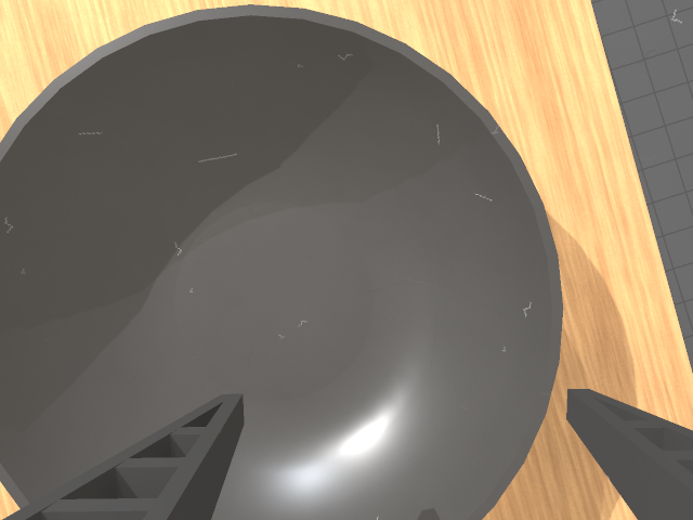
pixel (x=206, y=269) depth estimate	0.208 m.
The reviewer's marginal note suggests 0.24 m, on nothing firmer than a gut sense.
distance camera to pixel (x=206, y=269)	0.208 m.
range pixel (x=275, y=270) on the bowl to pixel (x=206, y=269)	0.024 m.
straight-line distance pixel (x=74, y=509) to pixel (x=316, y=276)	0.136 m.
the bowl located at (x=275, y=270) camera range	0.208 m.
